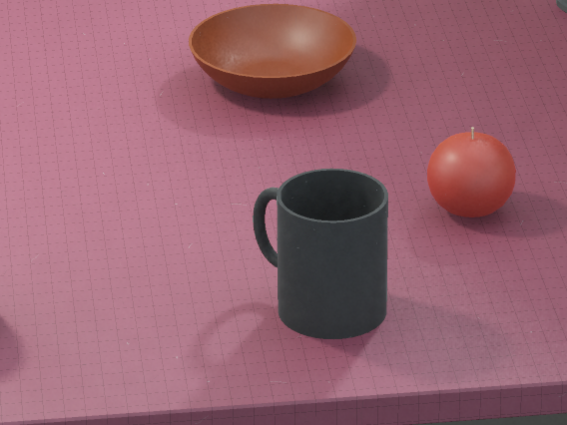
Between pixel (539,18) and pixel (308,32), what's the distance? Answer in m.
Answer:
0.24
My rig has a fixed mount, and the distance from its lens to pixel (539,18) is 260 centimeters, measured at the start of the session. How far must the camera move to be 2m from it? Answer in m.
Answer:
0.6
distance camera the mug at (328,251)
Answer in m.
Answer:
2.08
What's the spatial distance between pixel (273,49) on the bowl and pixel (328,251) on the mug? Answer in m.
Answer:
0.48
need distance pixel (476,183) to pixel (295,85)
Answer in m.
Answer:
0.25
